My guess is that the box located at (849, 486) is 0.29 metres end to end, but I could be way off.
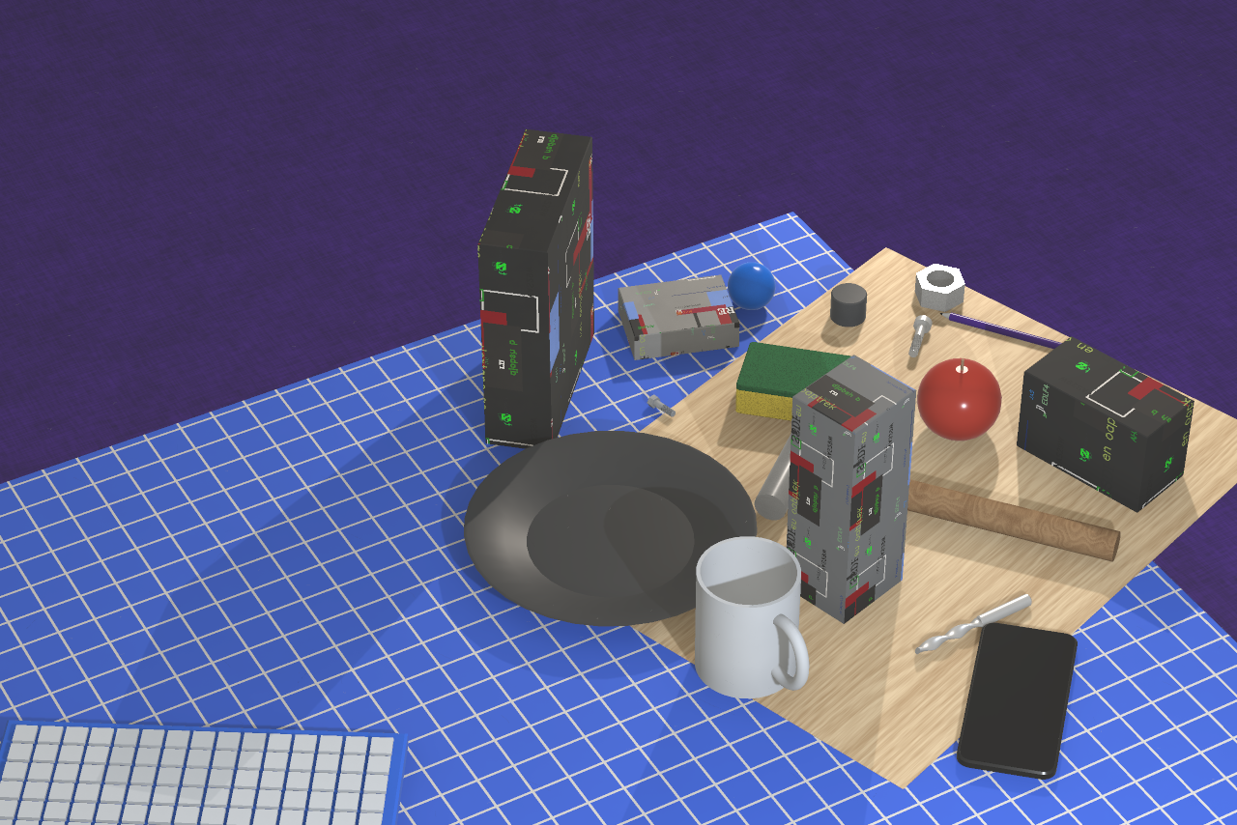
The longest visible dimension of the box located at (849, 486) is 0.21 metres.
